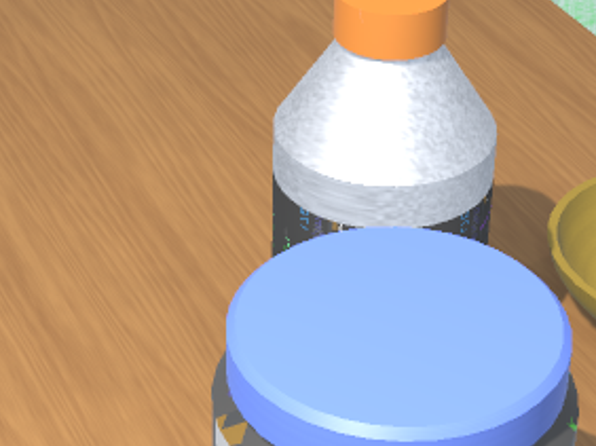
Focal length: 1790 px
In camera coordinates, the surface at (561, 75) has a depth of 27.7 inches.
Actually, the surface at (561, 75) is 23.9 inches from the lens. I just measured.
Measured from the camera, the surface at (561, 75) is 23.9 inches away.
